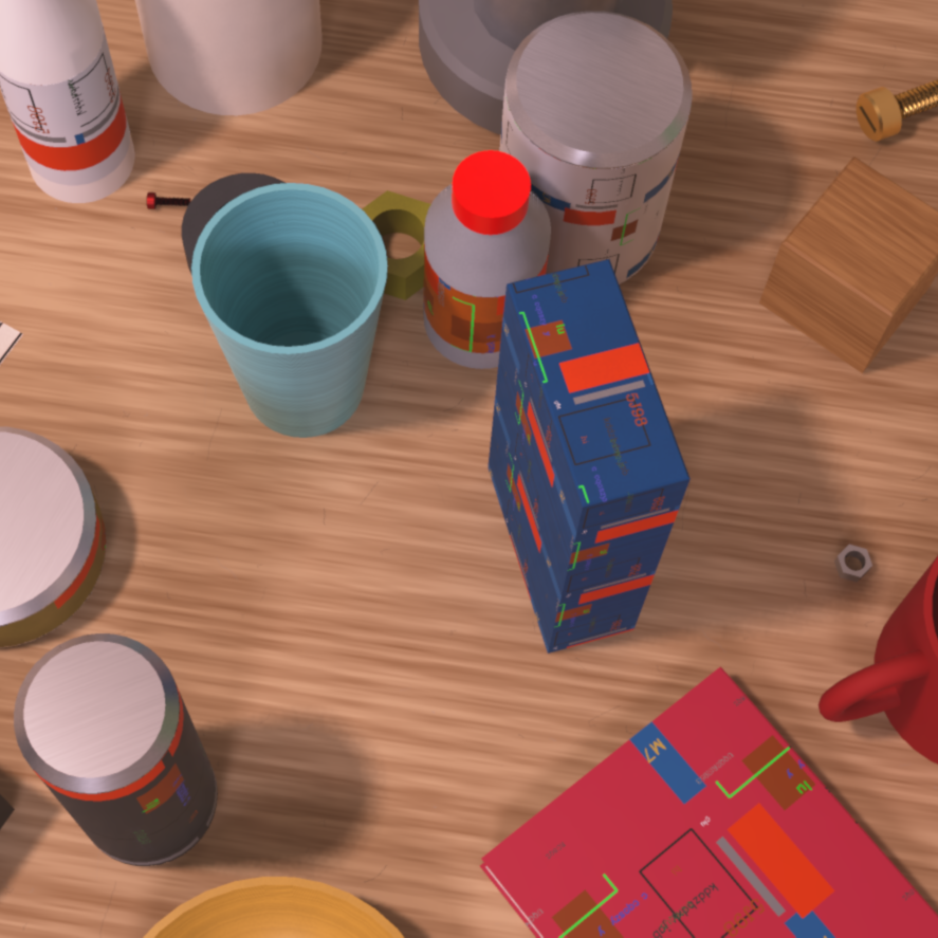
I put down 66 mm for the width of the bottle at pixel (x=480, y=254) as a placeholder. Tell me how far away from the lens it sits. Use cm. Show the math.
Real span ≈ 4.8 cm
Edges: (424, 256), (546, 262)
Span in pixels = √((546 − 424)² + (262 − 256)²) = 122 px
Focal length ≈ 1800 px
Distance from the camera = focal length × real span / span in pixels = 1800 × 4.8 / 122 = 70.8 cm
